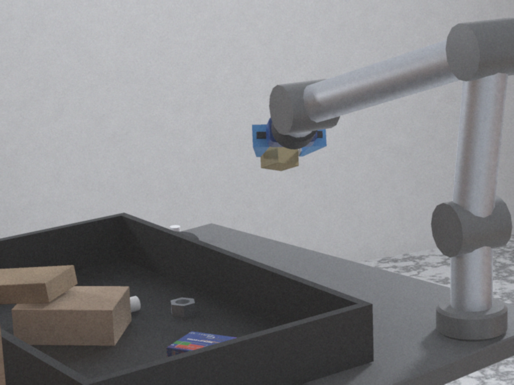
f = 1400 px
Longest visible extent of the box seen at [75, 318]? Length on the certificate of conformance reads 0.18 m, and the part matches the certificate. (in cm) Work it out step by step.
Physical span = 18.0 cm (given)
No estimate is needed, so the answer is 18.0 cm.
